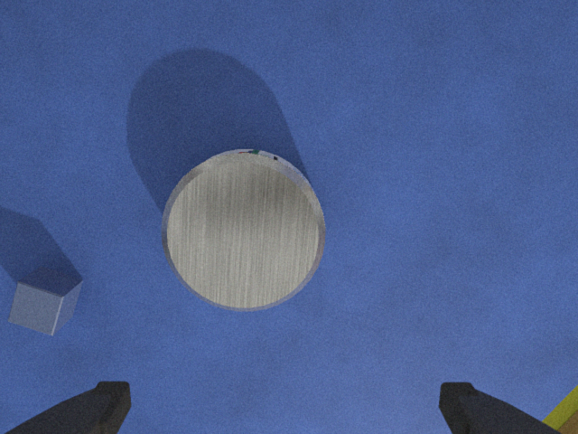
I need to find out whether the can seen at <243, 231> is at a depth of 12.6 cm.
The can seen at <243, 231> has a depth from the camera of 22.1 cm.
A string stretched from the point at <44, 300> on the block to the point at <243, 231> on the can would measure 11.8 cm.
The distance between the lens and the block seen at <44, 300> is 23.8 cm.
